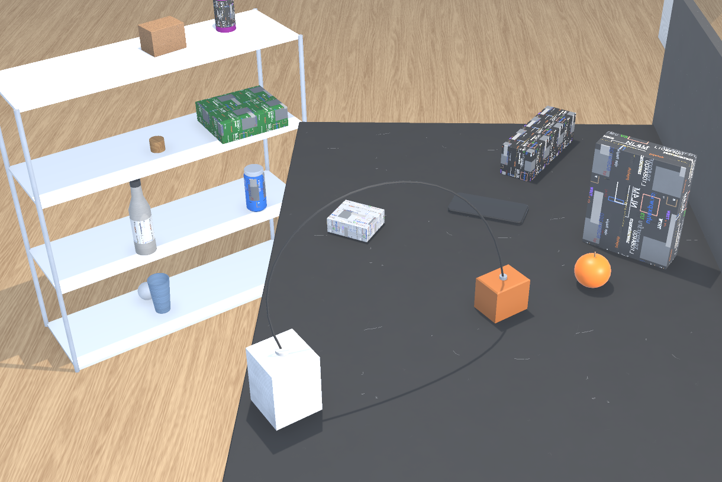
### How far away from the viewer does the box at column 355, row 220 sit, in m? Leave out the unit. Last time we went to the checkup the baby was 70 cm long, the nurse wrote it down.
1.81

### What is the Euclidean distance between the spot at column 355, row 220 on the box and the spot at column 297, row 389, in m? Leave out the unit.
0.5

